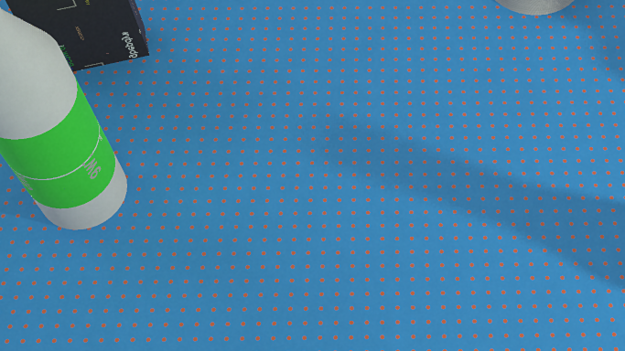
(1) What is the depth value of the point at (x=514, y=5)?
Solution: about 0.93 metres
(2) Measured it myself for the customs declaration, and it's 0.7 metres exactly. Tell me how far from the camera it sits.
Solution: 0.7 metres
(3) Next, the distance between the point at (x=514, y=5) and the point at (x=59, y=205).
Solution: about 0.35 metres
